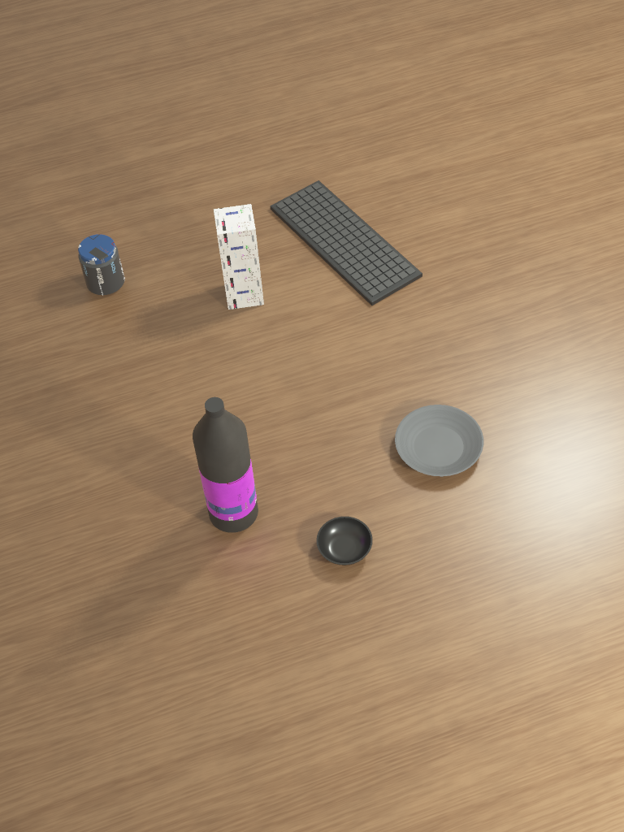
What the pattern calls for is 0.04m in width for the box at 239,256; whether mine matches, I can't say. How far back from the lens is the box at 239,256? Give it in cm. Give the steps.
Real size ≈ 7.0 cm
Edge pixels: (221, 259), (257, 254)
Size in pixels = √((257 - 221)² + (259 - 254)²) = 36 px
Focal length ≈ 1180 px
Depth = focal length × real size / size in pixels = 1180 × 7.0 / 36 = 229.4 cm
